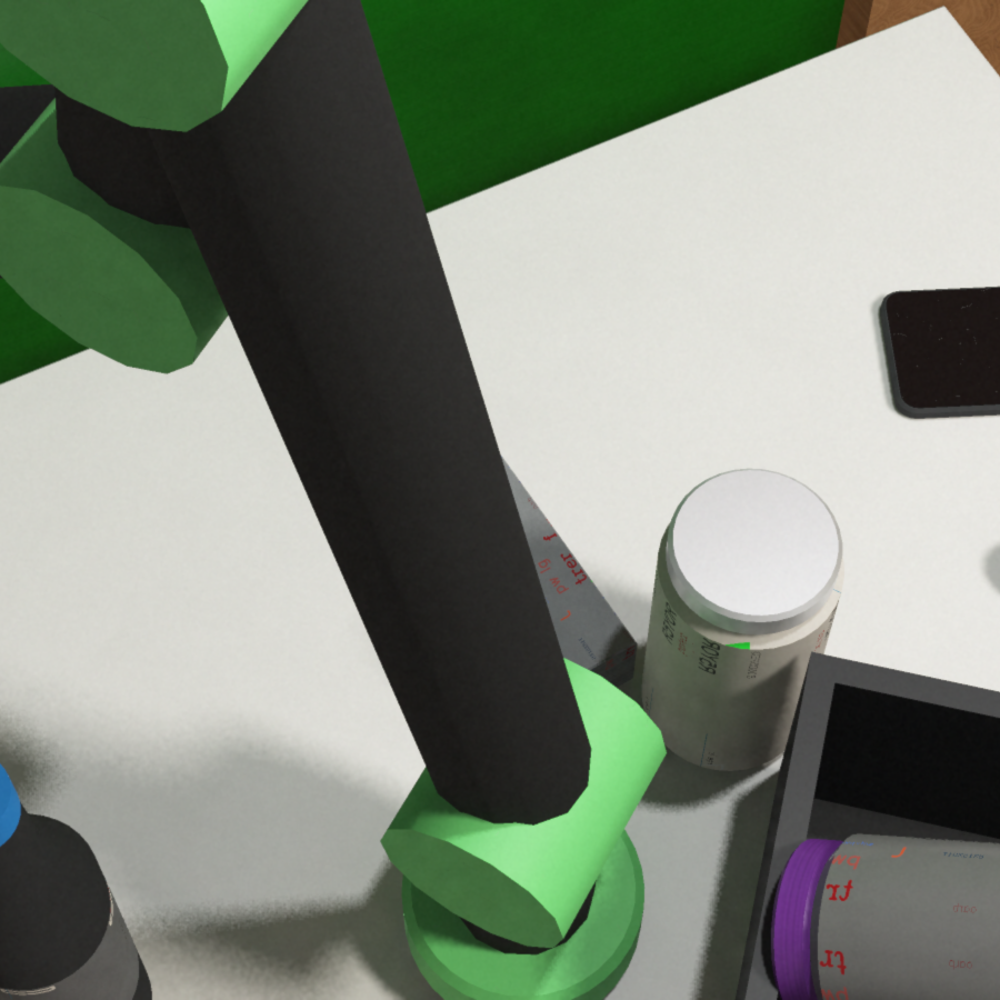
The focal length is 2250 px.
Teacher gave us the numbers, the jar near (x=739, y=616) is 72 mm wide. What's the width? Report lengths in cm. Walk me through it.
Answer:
Physical size = 7.2 cm, as given
So the width is 7.2 cm.
